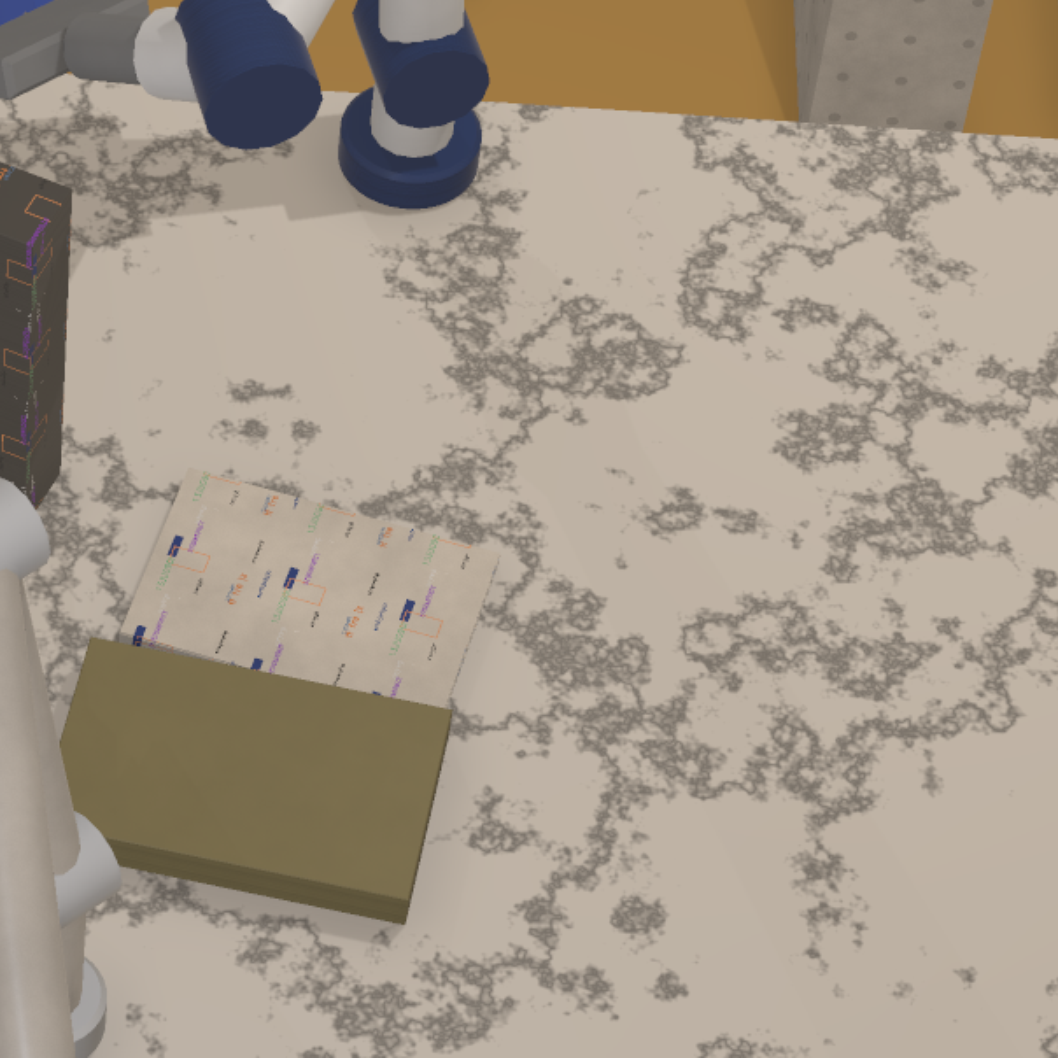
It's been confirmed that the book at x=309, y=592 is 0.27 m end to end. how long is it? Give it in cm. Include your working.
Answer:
True span: about 27.0 cm (your figure)
No estimate is needed, so the answer is 27.0 cm.
